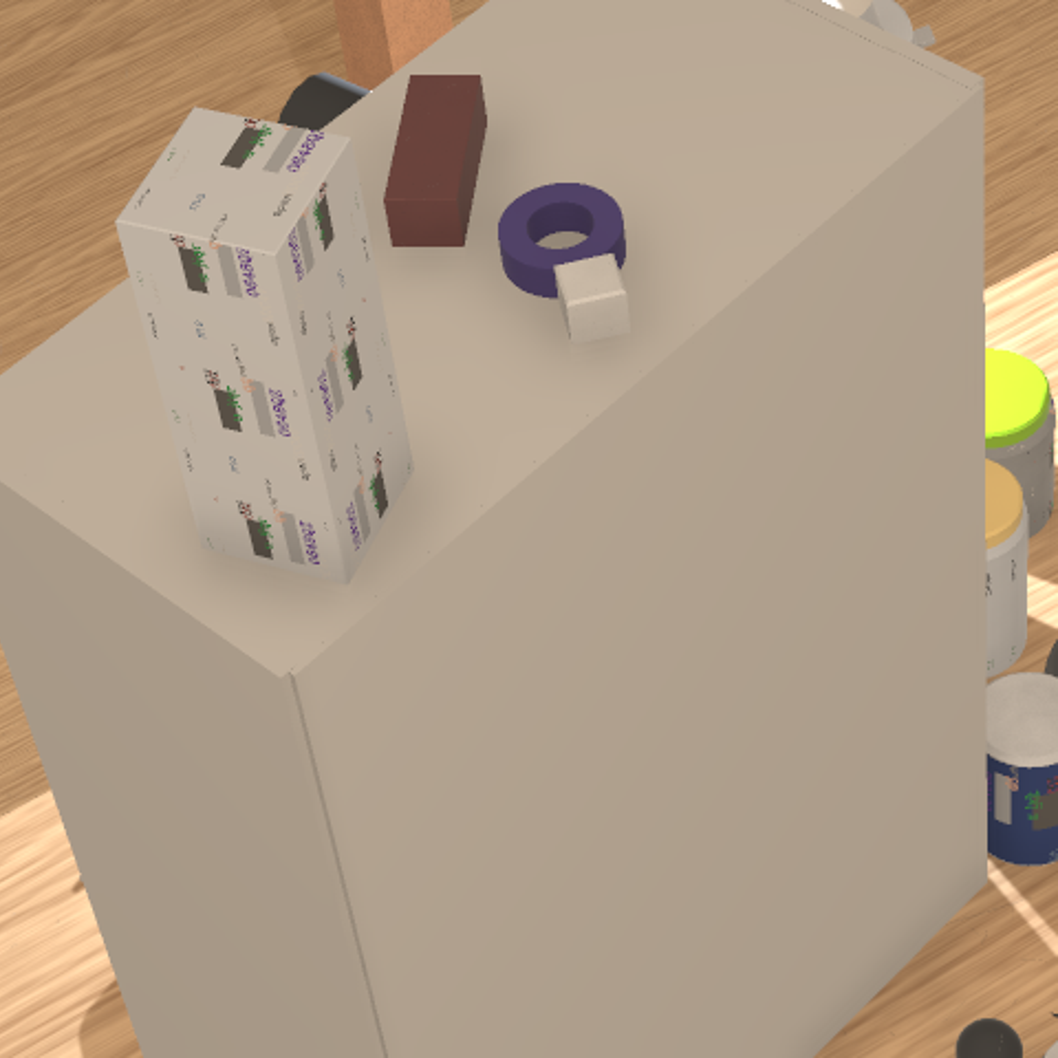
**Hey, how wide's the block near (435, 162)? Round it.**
4 centimeters.

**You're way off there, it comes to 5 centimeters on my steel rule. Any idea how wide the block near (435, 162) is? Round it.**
5 centimeters.

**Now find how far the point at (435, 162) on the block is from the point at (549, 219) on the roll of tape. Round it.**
8 centimeters.

